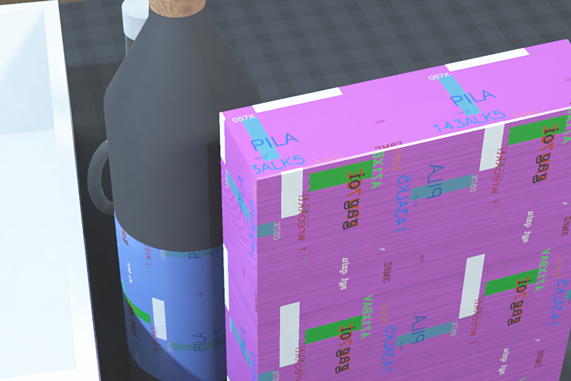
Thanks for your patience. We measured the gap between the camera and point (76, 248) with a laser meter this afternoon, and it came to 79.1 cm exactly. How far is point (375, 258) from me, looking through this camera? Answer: ~67.2 cm
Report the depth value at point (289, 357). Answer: ~69.7 cm
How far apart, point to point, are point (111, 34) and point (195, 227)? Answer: ~50.3 cm
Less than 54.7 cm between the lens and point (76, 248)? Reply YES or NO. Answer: NO
